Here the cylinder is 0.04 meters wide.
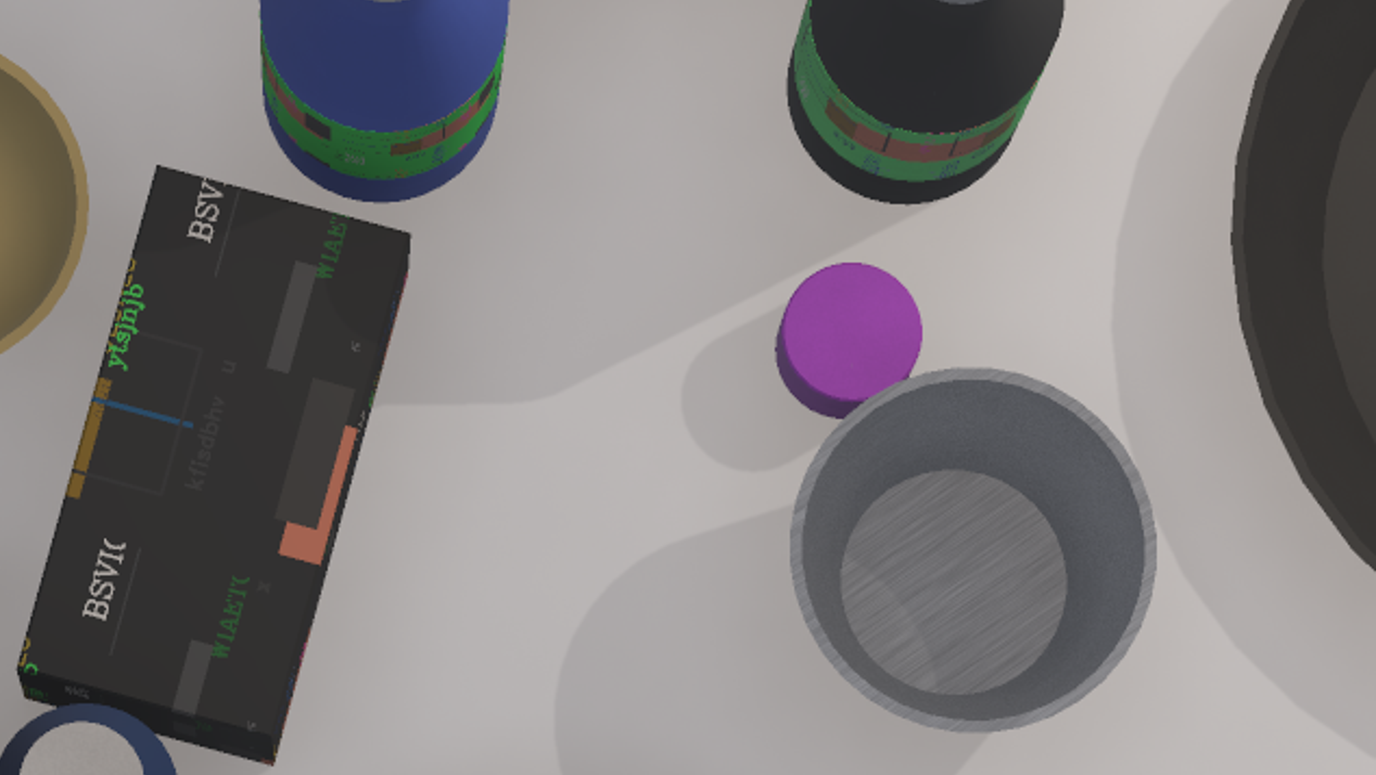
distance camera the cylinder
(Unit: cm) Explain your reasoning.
Real span ≈ 4.0 cm (given)
Endpoints: (781, 375), (910, 294)
Span in pixels = √((910 − 781)² + (375 − 294)²) = 152 px
Focal length ≈ 9720 px
Distance from the camera = focal length × real span ÷ span in pixels = 9720 × 4.0 ÷ 152 = 255.8 cm
